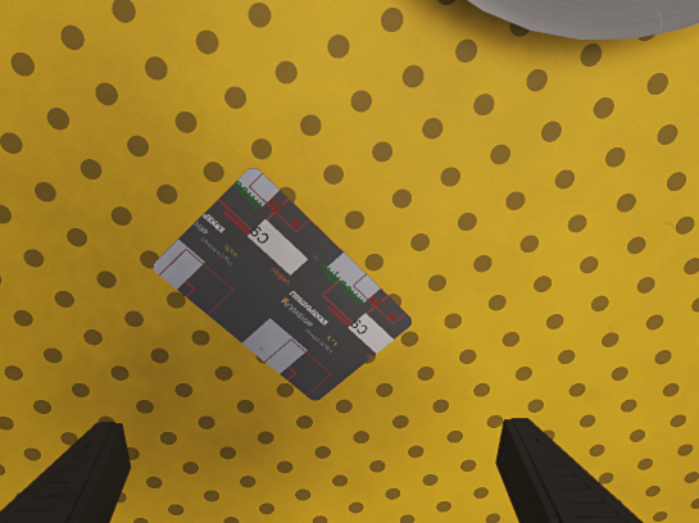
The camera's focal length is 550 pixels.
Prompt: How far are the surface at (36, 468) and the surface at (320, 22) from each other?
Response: It's about 212 millimeters.

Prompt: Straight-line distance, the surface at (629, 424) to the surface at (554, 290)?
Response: My estimate is 80 millimeters.

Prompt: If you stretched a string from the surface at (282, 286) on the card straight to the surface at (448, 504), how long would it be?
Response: Around 135 millimeters.

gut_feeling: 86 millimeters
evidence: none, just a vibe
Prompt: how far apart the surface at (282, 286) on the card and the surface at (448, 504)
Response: Close to 135 millimeters.

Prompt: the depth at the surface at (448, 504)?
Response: Maybe 255 millimeters.

